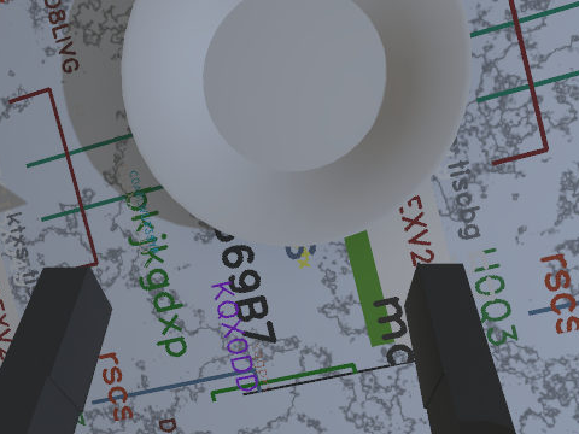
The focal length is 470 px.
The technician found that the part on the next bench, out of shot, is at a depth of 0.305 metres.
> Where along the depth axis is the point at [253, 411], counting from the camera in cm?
24.1 cm
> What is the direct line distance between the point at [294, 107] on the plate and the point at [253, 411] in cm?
15.3 cm
